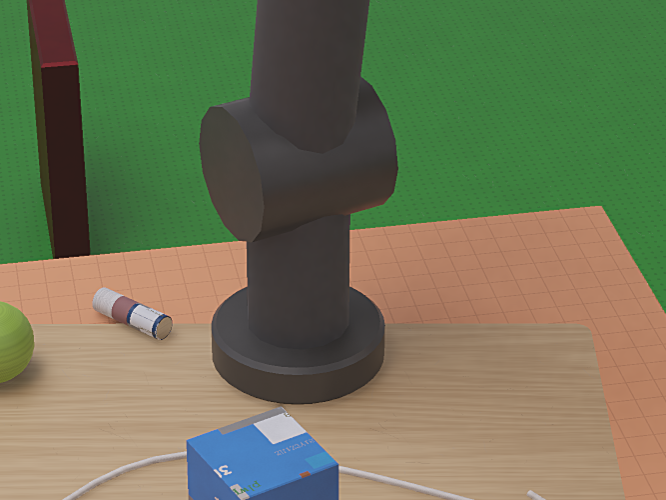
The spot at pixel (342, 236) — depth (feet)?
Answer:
5.4 ft
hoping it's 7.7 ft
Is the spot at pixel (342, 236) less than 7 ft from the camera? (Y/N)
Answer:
Y
